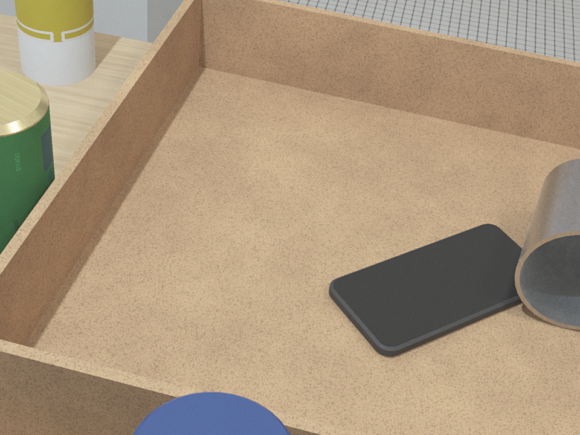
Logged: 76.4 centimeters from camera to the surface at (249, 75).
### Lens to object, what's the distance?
The camera is 76.4 centimeters from the surface at (249, 75).

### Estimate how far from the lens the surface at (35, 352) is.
That's 45.1 centimeters.

